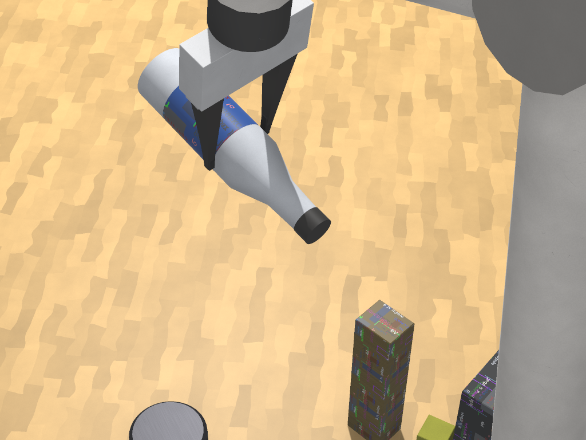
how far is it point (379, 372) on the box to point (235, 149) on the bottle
Somewhere around 29.3 cm.
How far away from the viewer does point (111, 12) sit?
Its depth is about 183.5 cm.
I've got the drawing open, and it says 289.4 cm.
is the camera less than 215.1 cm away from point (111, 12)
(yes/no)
No.
